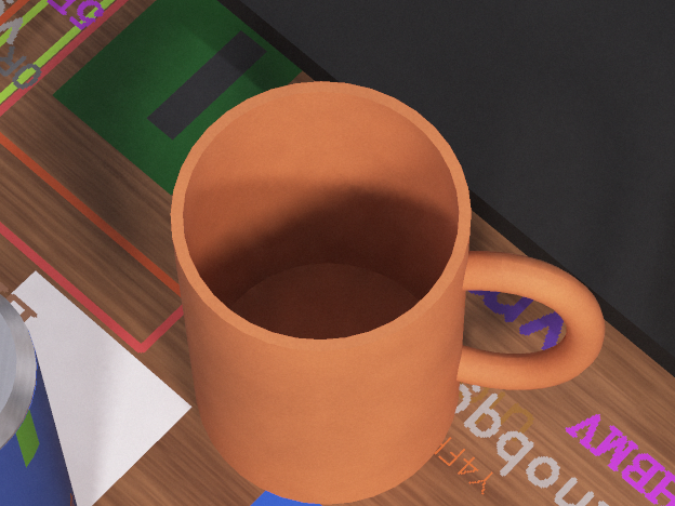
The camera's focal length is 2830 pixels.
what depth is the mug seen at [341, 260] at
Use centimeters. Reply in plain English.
Around 79.8 centimetres.

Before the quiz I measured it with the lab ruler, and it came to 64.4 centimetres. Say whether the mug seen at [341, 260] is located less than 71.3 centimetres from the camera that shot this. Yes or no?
Yes.

